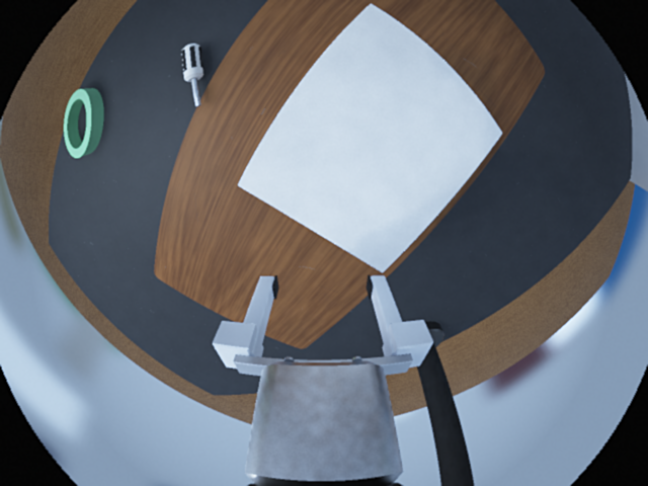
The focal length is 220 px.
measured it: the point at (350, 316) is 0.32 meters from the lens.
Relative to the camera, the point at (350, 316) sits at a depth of 0.32 meters.
